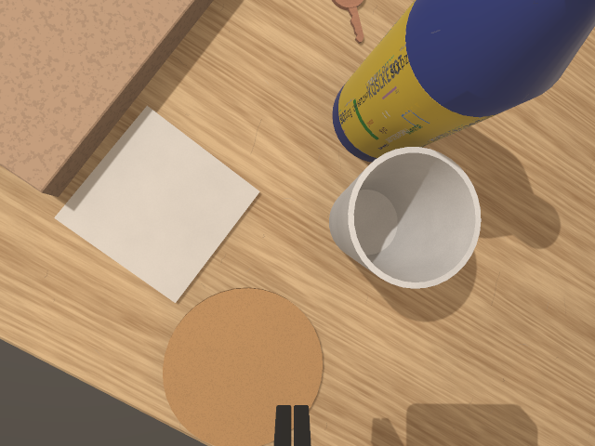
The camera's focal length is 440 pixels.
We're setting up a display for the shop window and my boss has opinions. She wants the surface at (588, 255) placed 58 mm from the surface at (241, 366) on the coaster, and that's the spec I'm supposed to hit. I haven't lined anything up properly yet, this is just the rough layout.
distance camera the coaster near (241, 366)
approx. 274 mm

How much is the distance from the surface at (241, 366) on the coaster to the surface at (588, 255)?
approx. 261 mm

